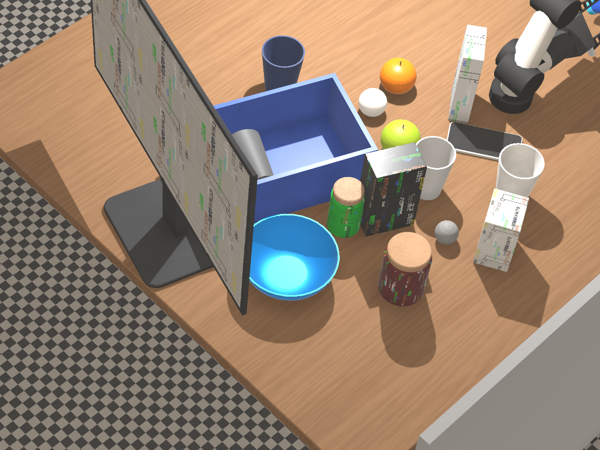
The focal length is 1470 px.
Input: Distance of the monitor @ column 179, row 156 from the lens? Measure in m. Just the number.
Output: 2.45
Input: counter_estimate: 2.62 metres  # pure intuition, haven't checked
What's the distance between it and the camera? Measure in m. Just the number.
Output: 2.45
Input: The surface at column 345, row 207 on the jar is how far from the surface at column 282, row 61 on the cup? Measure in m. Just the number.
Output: 0.41
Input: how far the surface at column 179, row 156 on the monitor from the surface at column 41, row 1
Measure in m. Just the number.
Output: 1.6
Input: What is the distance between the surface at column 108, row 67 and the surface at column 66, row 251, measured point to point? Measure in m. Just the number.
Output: 0.87
